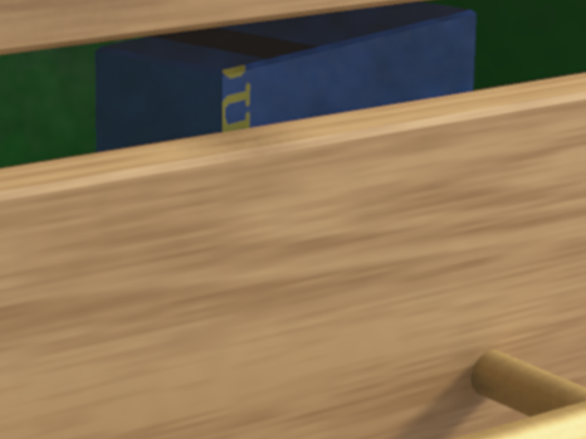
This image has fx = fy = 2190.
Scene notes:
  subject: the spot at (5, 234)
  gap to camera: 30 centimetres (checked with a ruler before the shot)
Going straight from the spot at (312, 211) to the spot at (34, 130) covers 22 centimetres.
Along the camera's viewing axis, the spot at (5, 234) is 30 centimetres out.
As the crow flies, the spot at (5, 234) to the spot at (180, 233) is 3 centimetres.
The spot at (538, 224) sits 36 centimetres from the camera.
